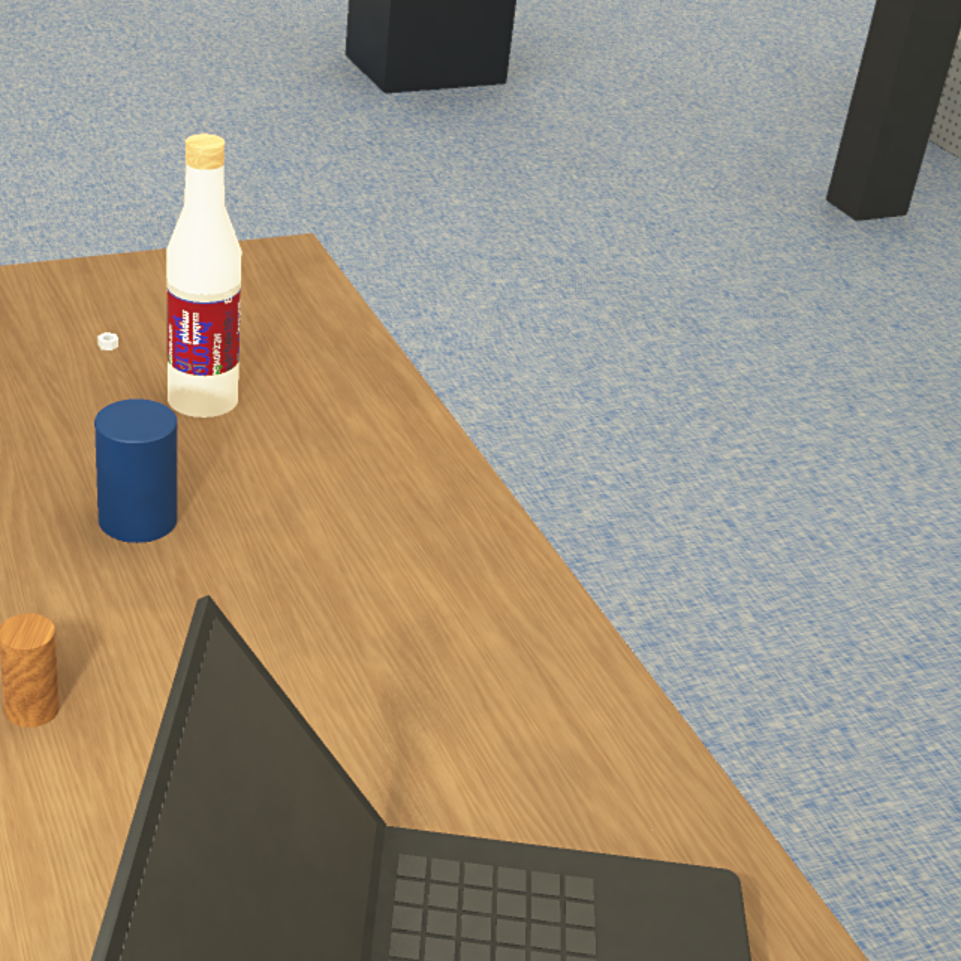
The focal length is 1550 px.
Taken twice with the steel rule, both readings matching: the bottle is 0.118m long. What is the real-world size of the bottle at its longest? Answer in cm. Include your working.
Real size = 11.8 cm (from the question)
So the length is 11.8 cm.
